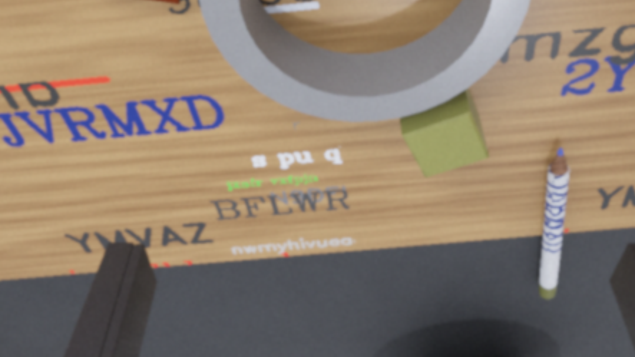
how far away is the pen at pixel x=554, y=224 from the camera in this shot roughly 29.4 centimeters
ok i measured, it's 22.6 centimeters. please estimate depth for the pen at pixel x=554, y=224 22.6 centimeters
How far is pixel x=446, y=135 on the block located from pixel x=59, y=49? roughly 10.9 centimeters
